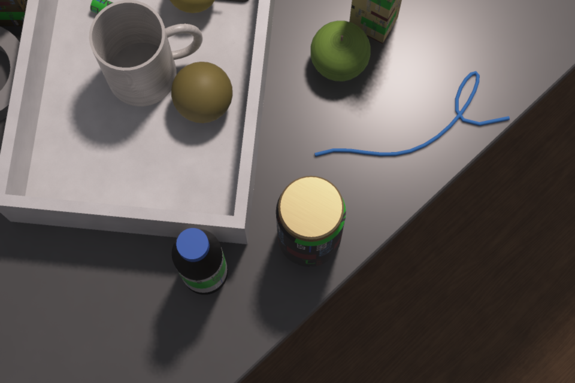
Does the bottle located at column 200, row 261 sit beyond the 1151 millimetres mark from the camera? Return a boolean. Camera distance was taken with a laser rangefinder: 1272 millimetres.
true
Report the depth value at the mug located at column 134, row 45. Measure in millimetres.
approx. 1509 millimetres
